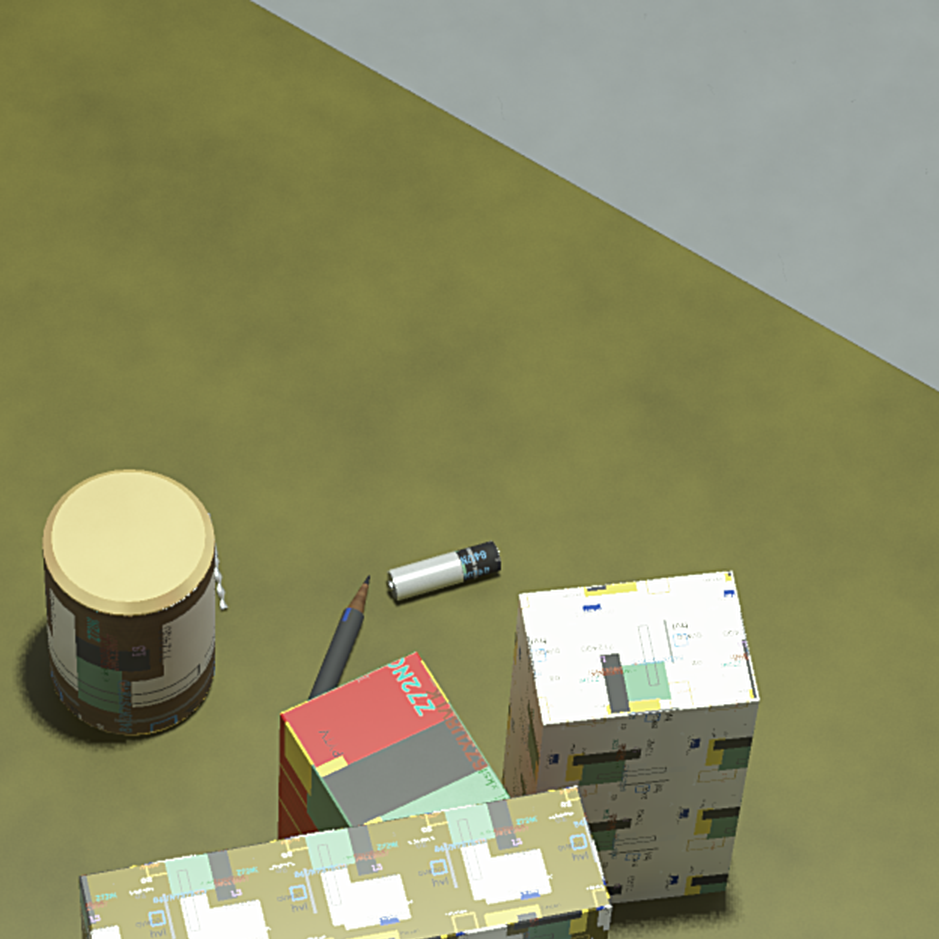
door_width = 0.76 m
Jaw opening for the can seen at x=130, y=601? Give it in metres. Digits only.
0.07
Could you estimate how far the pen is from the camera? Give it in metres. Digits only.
2.24
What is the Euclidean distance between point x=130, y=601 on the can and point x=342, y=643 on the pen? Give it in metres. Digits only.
0.14
